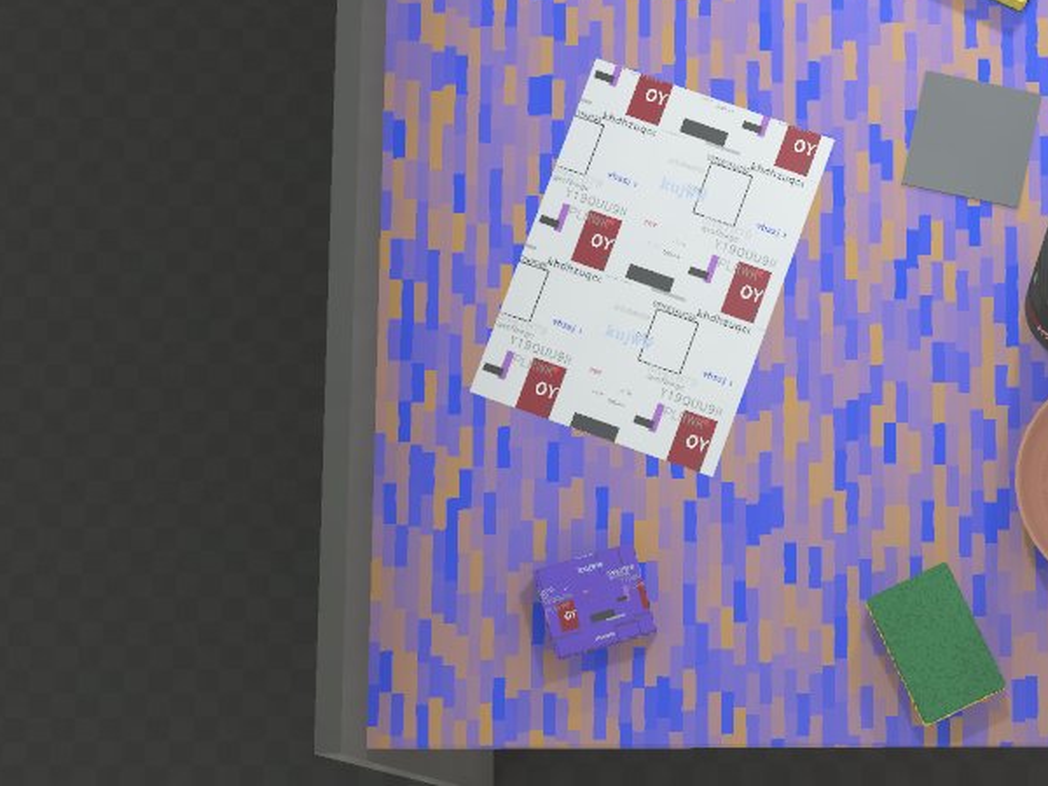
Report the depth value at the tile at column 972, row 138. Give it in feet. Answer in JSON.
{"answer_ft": 8.3}

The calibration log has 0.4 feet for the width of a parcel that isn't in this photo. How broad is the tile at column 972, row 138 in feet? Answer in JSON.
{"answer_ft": 0.3}

